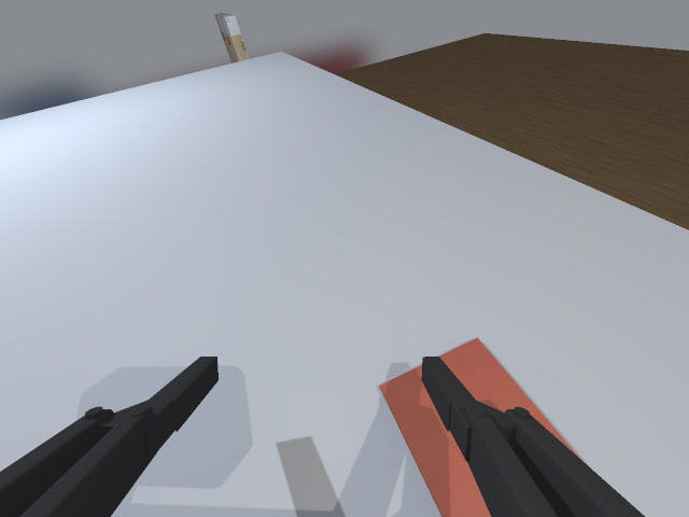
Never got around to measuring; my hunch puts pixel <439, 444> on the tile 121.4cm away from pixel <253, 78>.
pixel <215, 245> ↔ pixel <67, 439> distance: 20.5cm.
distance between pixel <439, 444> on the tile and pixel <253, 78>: 93.5cm.
